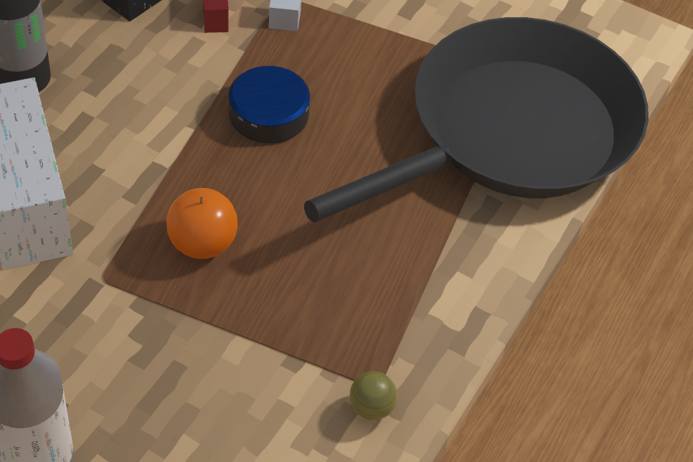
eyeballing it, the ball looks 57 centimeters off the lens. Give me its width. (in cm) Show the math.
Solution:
Depth: about 127.5 cm
Edge pixels: (349, 396), (397, 396)
Size in pixels = 397 - 349 = 48 px
Focal length: about 1450 px
True size = depth * size in pixels / focal length = 127.5 * 48 / 1450 = 4.2 cm
